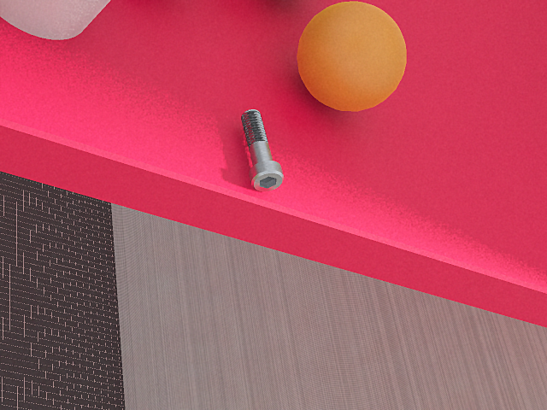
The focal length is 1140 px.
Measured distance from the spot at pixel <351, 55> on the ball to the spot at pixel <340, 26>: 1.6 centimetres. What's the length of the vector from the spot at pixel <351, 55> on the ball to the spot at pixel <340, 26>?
1.6 centimetres.
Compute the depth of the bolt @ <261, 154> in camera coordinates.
About 52.3 centimetres.
